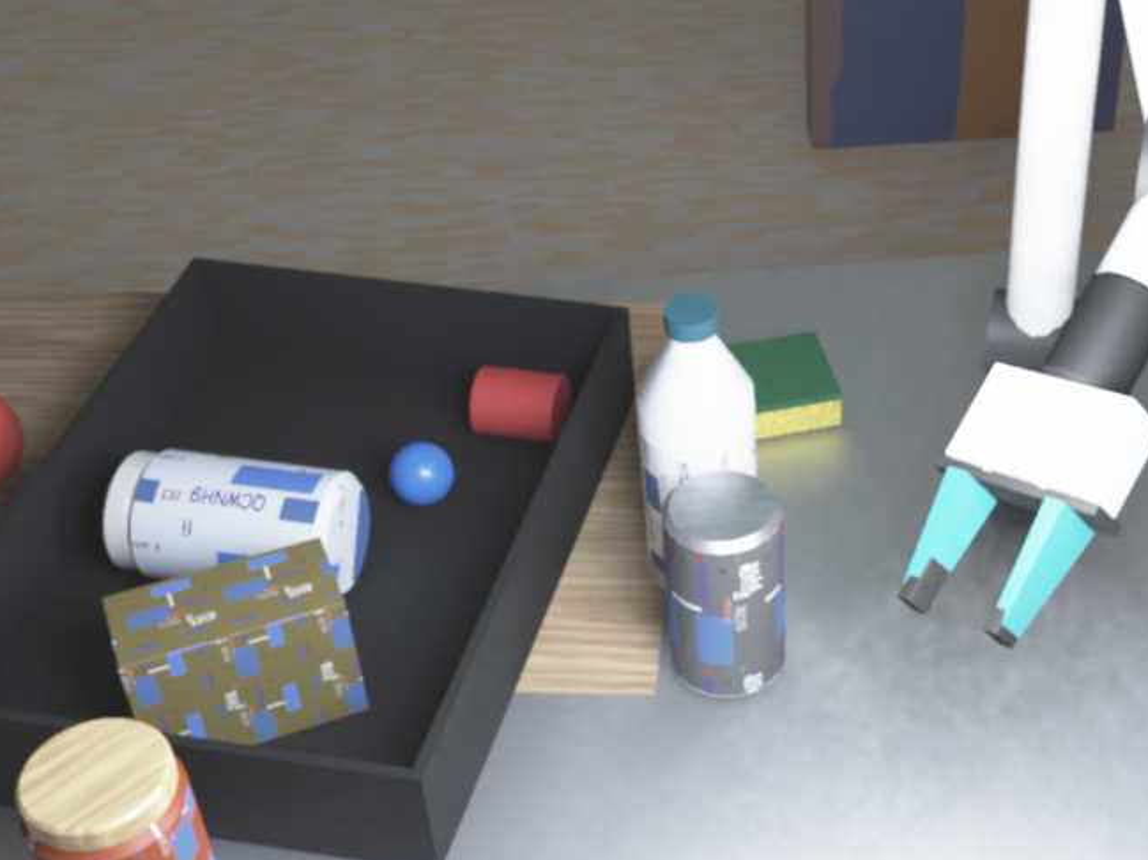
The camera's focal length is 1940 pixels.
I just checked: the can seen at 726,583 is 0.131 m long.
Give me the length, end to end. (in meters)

0.131 m

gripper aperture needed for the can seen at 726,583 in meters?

0.063 m

